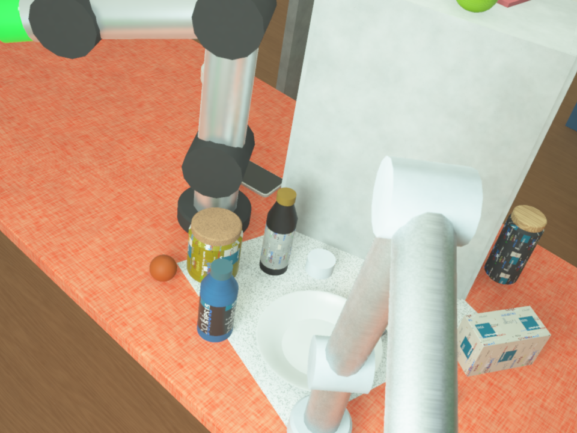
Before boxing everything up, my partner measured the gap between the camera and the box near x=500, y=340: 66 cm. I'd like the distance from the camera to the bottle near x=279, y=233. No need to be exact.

approximately 72 cm

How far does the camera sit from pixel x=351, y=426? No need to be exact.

approximately 59 cm

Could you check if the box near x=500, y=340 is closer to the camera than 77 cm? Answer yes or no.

yes

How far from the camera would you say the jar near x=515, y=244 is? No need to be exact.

approximately 76 cm

